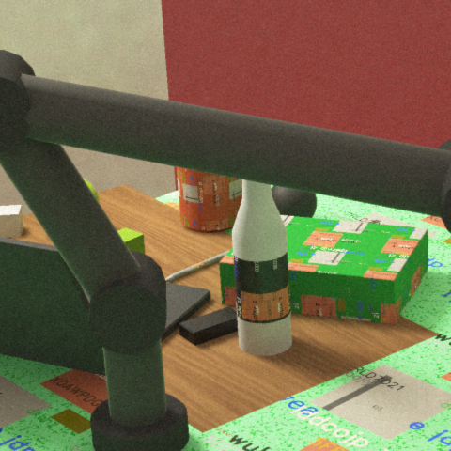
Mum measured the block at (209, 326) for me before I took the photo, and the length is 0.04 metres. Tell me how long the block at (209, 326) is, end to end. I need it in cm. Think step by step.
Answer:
Physical size ~ 4.0 cm, as given
So the length is 4.0 cm.
